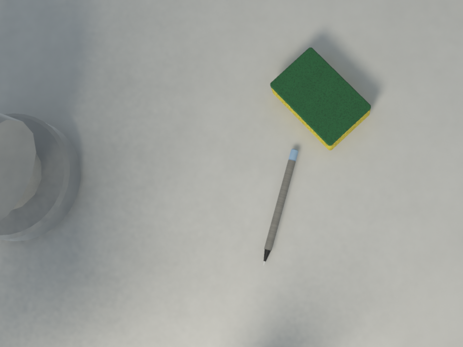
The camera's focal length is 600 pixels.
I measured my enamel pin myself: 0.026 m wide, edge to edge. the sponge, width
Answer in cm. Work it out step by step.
Distance from the camera ≈ 63.1 cm
Opposite edges: (299, 119), (341, 77)
Size in pixels = √((341 − 299)² + (119 − 77)²) = 59 px
True size = distance from the camera × size in pixels / focal length = 63.1 × 59 / 600 = 6.2 cm
